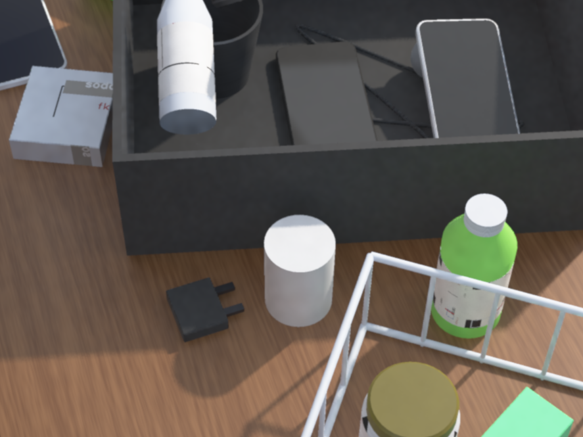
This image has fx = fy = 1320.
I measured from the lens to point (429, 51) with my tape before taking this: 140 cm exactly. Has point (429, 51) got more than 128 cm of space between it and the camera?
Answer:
Yes.
